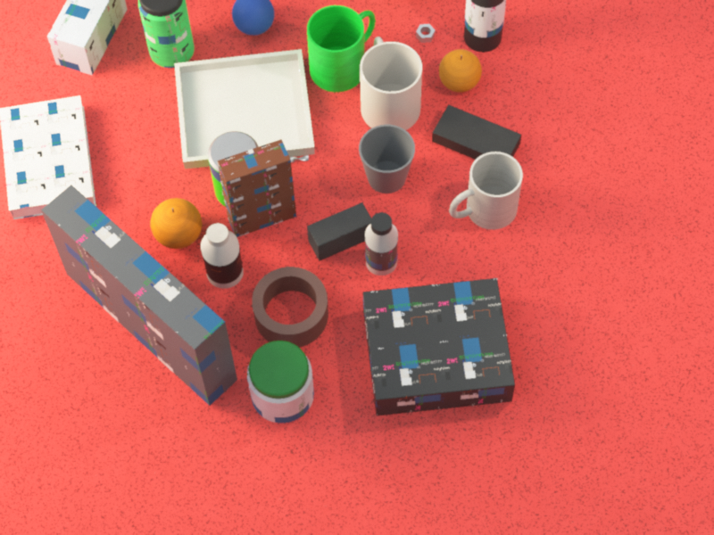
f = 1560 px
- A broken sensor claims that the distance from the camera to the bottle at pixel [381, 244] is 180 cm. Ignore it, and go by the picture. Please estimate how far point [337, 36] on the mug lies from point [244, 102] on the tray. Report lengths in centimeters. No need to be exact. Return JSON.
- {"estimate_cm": 18}
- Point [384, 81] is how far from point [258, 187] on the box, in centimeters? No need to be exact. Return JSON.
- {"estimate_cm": 33}
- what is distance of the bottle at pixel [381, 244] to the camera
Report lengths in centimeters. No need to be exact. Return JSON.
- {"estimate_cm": 217}
